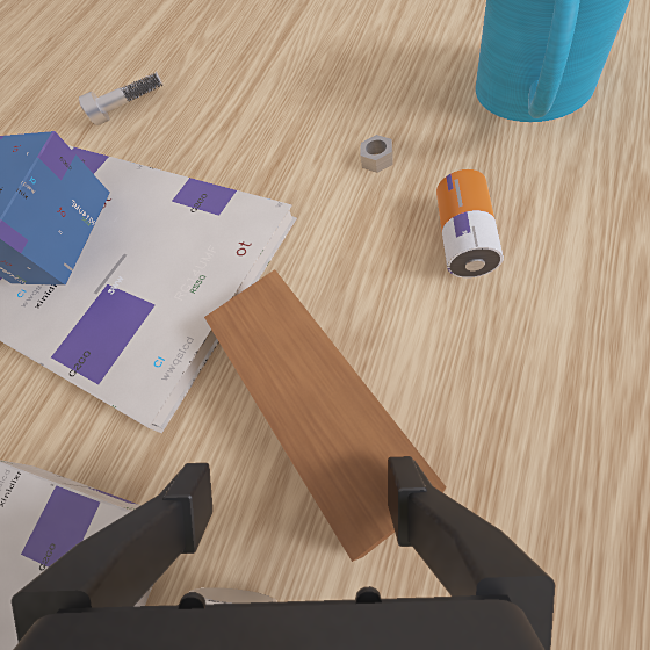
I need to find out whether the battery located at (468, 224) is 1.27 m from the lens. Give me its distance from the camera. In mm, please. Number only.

198

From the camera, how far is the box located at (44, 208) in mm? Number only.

235

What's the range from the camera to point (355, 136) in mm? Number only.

278

